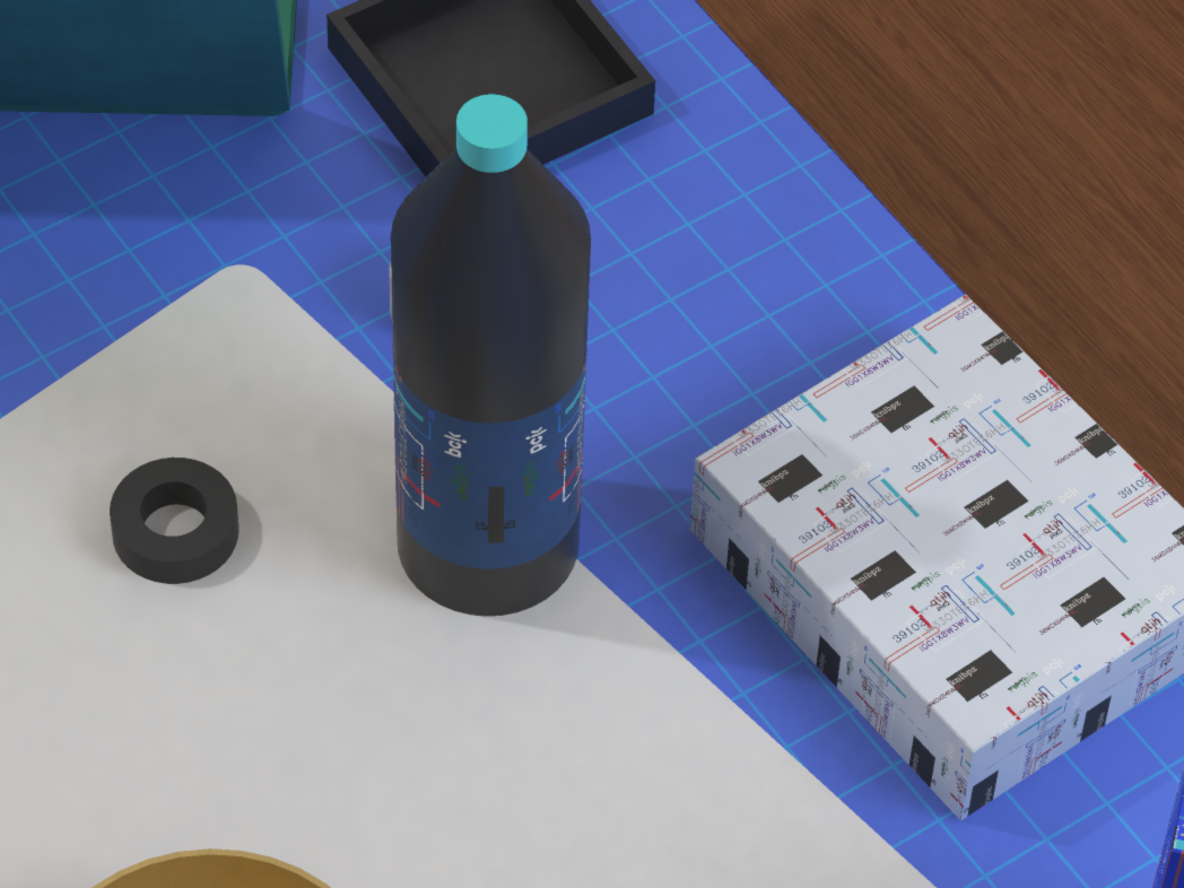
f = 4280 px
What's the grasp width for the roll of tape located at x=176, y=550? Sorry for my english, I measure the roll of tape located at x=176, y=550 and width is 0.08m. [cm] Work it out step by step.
Real span ≈ 8.0 cm (as stated)
There's nothing to calculate: the width is 8.0 cm.
